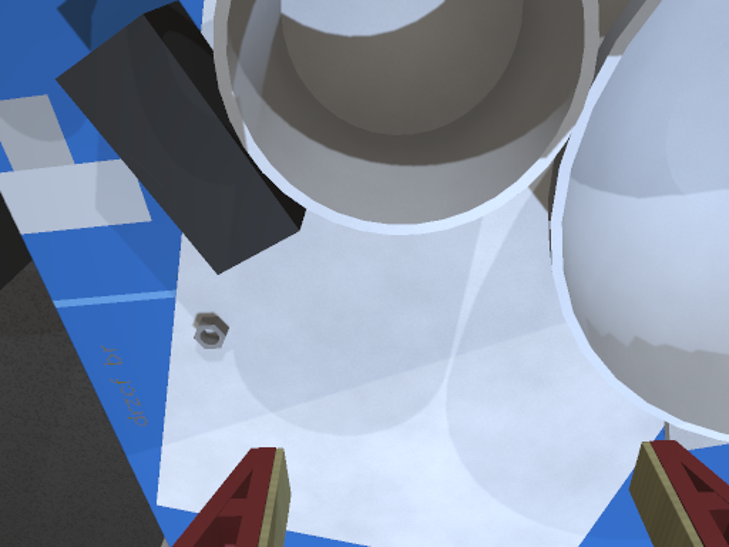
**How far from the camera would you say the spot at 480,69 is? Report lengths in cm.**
Approximately 20.1 cm.

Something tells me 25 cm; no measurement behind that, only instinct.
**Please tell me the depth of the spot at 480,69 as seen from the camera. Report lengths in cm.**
Approximately 20.1 cm.

